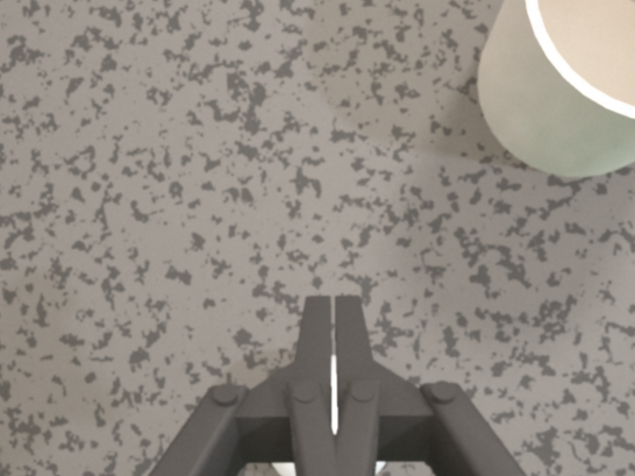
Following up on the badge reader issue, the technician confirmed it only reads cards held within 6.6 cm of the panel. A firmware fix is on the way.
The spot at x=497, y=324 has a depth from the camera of 30 cm.
